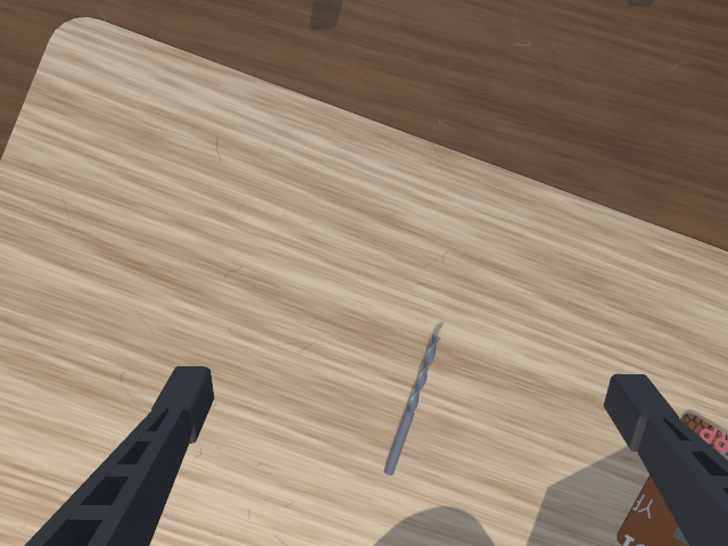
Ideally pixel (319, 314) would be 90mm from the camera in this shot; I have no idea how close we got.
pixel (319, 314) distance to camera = 183mm
